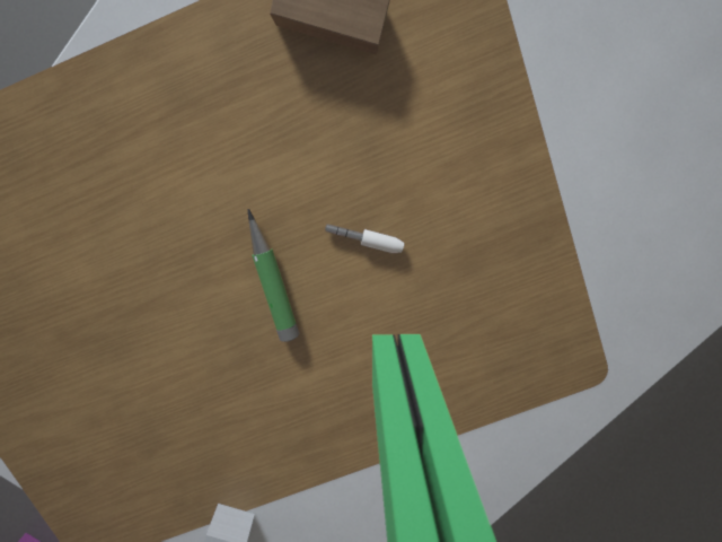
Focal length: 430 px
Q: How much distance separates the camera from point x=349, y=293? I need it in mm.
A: 355 mm
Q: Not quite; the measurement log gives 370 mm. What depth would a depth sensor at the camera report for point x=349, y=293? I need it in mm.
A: 370 mm
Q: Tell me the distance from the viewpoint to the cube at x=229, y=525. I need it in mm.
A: 401 mm
